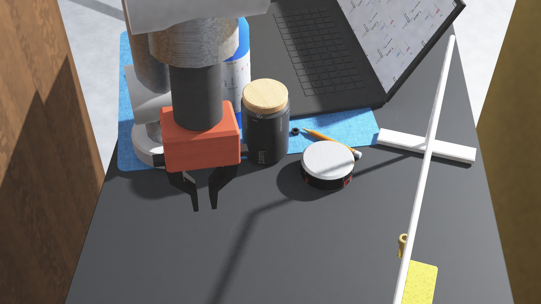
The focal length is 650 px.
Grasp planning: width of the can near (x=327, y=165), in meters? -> 0.08 m
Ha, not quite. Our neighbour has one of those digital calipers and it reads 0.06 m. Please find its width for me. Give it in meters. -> 0.06 m
